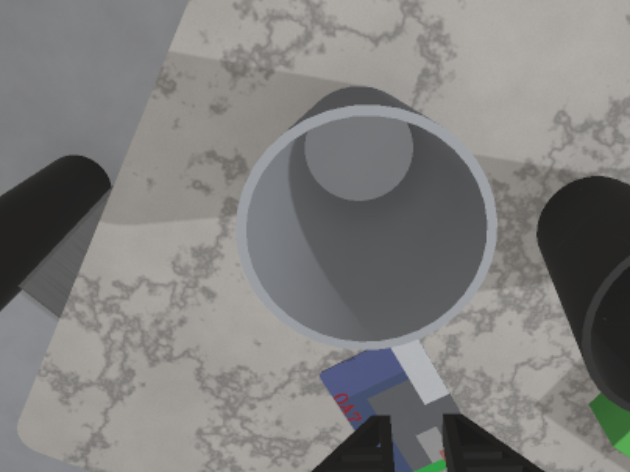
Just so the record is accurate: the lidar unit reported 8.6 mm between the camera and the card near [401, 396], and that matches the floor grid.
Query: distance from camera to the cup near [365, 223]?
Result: About 291 mm
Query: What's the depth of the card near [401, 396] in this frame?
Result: Roughly 353 mm. The 8.6 mm figure must have the wrong number or unit.
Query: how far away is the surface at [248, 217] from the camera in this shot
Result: About 204 mm
